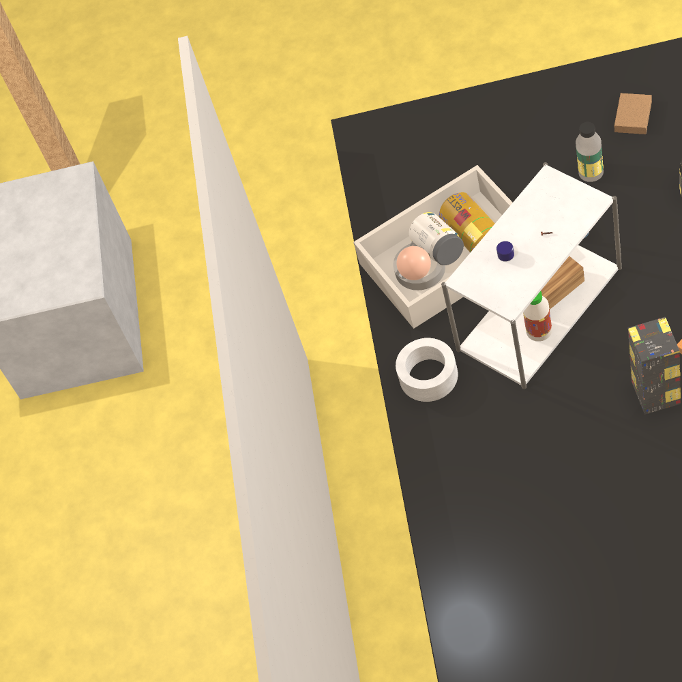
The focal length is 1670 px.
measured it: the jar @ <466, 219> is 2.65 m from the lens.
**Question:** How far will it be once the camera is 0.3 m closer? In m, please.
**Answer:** 2.35 m

